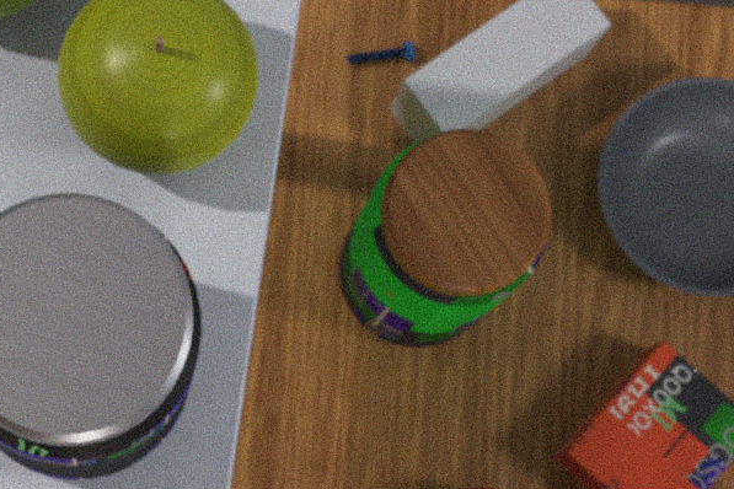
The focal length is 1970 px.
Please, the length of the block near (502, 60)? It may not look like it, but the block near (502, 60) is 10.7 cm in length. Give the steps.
Physical size = 10.7 cm, as given
No estimate is needed, so the answer is 10.7 cm.
